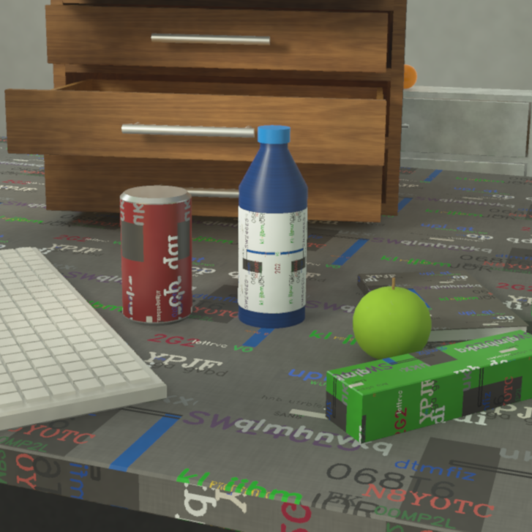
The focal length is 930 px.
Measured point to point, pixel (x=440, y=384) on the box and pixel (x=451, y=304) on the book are 24 centimetres apart.
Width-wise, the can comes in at 6 centimetres.
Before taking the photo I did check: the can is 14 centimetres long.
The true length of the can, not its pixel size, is 14 centimetres.
